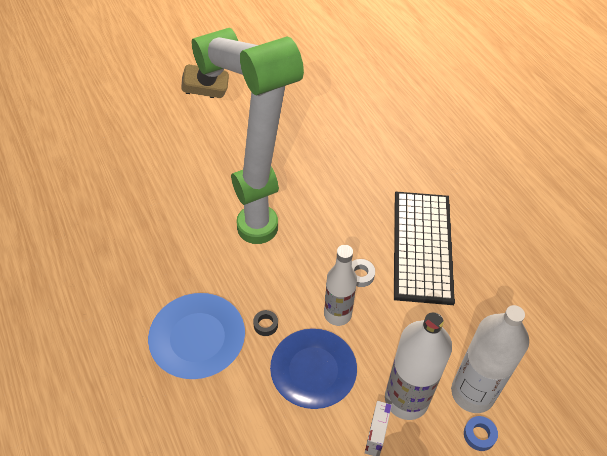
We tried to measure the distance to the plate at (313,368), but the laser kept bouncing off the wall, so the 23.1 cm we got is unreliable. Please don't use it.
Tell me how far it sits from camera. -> 134.9 cm
